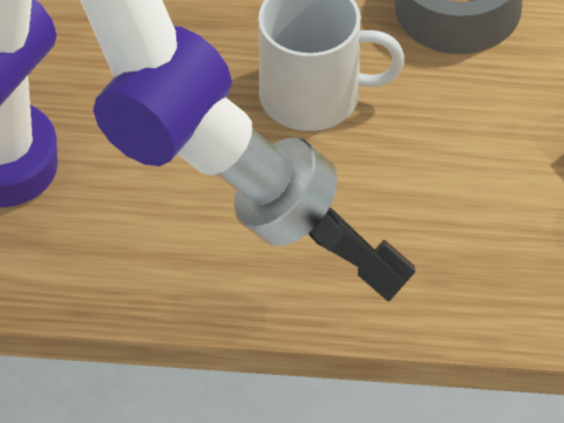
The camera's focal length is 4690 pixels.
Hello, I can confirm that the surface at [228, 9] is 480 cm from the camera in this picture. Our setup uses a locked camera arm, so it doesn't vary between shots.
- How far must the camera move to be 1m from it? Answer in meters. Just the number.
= 3.8
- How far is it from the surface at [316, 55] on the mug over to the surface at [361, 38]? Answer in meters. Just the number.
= 0.06
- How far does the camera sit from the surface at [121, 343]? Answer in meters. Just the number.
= 4.53
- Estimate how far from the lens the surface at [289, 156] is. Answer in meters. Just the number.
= 4.31
